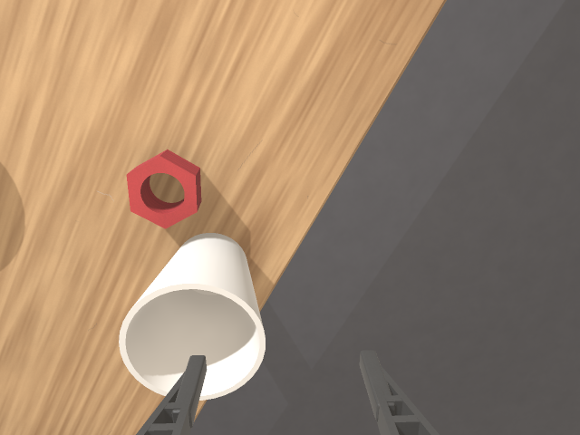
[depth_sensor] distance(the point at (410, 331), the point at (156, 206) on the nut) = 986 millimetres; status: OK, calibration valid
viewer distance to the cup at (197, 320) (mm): 218
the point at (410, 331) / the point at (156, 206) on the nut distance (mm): 986
